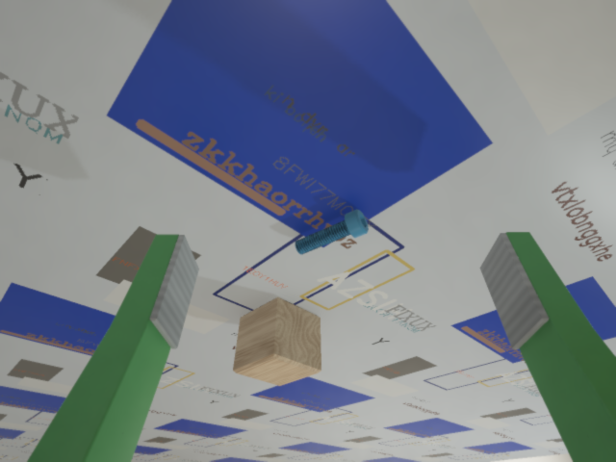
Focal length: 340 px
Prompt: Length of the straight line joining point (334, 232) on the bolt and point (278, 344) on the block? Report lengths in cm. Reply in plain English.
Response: Between point (334, 232) on the bolt and point (278, 344) on the block, the distance is 6.3 cm.

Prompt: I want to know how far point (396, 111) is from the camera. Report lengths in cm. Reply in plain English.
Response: The camera is separated from point (396, 111) by 9.4 cm.

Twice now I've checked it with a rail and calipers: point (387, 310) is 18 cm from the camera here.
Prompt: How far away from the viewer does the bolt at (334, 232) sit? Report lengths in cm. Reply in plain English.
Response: The camera sees the bolt at (334, 232) at a depth of 12.3 cm.

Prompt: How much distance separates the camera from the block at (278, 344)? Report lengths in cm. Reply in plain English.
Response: The block at (278, 344) has a depth from the camera of 15.4 cm.

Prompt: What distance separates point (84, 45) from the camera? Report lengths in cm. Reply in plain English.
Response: The z-distance from the camera to point (84, 45) is 8.1 cm.

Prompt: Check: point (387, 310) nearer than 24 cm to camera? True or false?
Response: true

